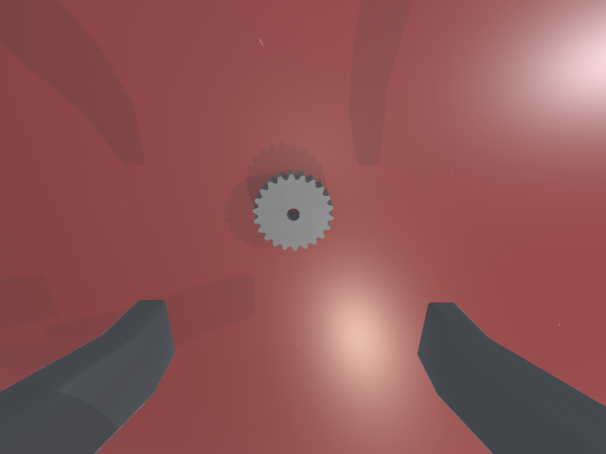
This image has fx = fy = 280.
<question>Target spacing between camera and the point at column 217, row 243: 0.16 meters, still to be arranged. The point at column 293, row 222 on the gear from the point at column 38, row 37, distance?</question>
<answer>0.121 meters</answer>
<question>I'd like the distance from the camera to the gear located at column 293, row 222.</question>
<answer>0.126 meters</answer>
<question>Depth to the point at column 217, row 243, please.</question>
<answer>0.141 meters</answer>
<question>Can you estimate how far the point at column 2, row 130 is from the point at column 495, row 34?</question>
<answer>0.207 meters</answer>
